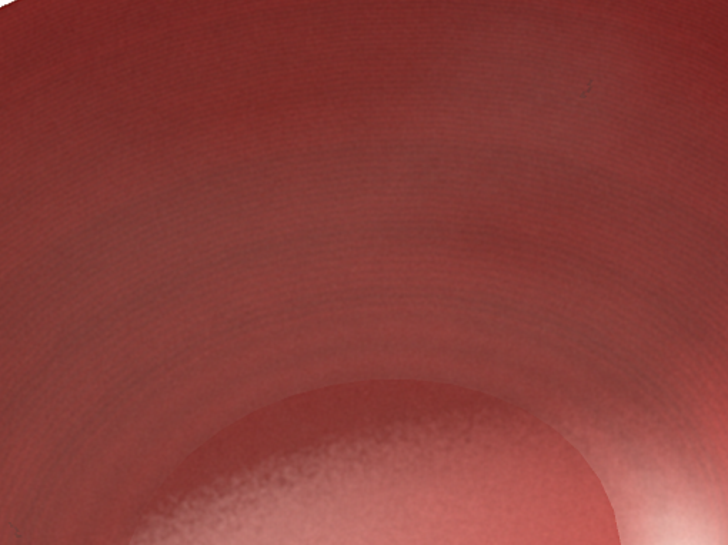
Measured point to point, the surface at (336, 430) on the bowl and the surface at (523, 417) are 0.026m apart.
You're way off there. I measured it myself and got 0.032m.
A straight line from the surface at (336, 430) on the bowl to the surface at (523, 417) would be 0.032m long.
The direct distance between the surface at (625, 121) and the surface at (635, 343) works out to 0.039m.
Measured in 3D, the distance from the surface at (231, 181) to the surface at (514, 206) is 0.051m.
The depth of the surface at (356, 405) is 0.393m.
